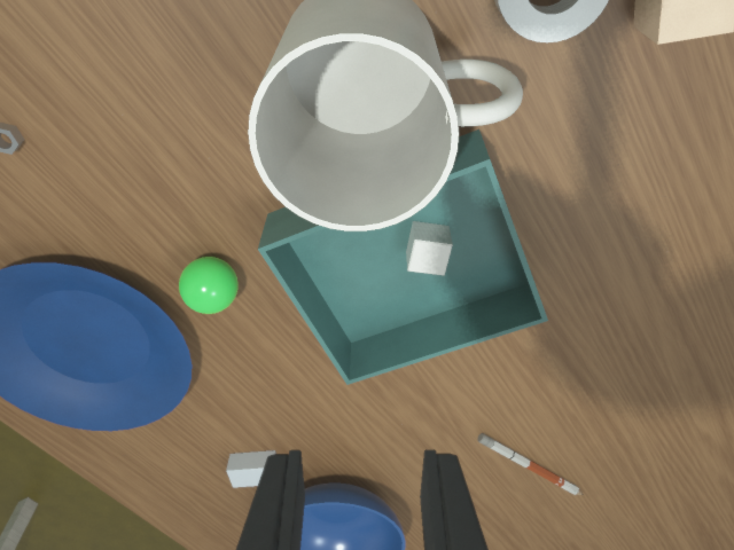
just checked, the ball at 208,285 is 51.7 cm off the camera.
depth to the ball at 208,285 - 51.7 cm
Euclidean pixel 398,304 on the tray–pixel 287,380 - 15.3 cm
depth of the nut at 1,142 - 48.9 cm
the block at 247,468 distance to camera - 68.9 cm
